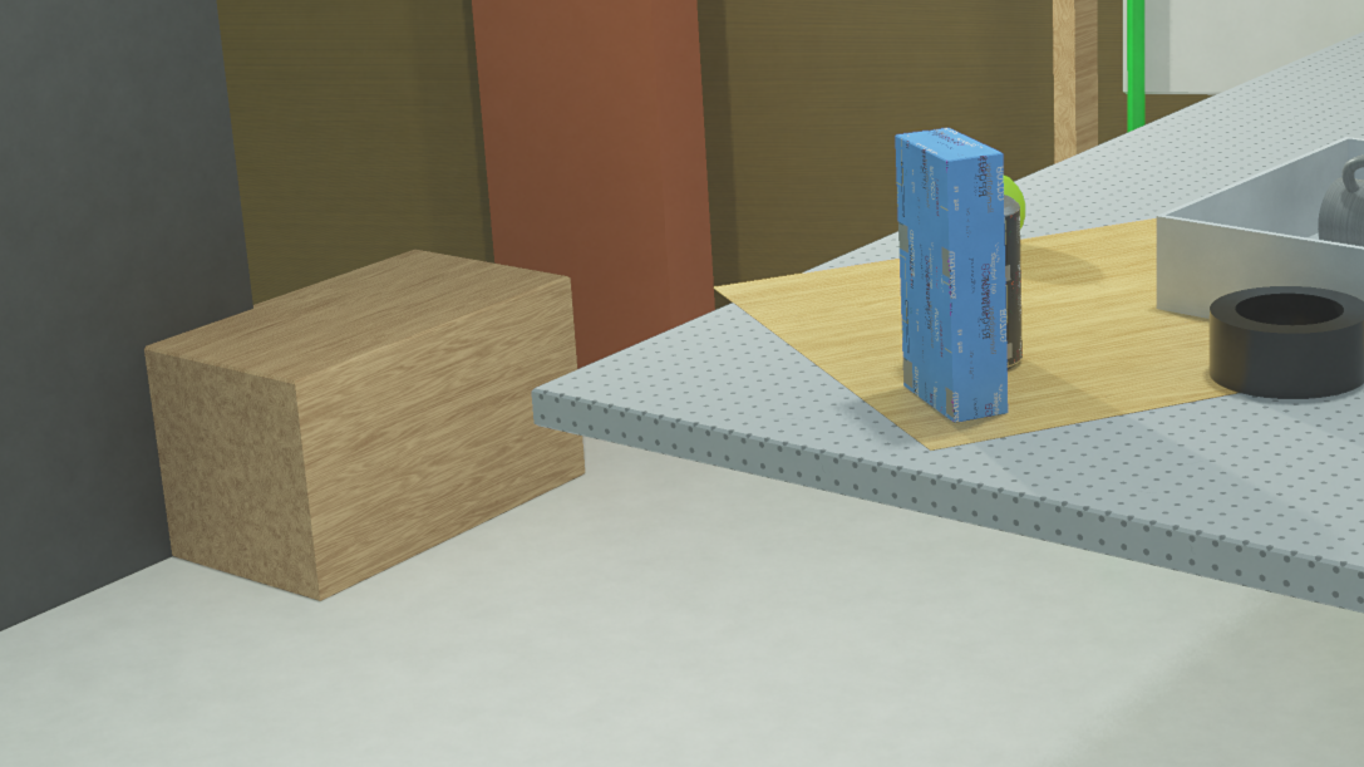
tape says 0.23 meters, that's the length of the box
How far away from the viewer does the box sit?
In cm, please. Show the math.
True size = 23.0 cm (your figure)
Edges: (948, 128), (958, 420)
Size in pixels = sqrt((958 - 948)^2 + (420 - 128)^2) = 292 px
Focal length ≈ 2410 px
Depth = focal length * true size / size in pixels = 2410 * 23.0 / 292 = 189.8 cm
